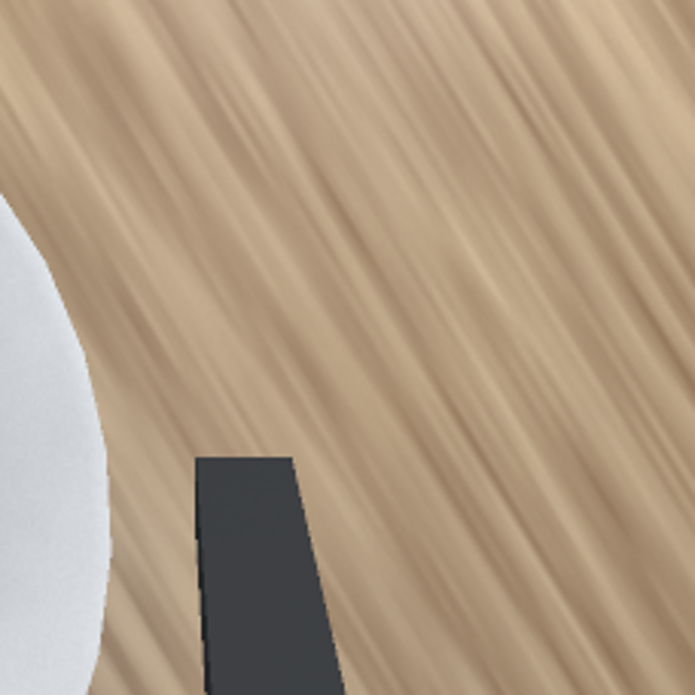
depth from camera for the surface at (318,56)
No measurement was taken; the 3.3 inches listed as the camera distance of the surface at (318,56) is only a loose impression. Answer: 6.9 inches
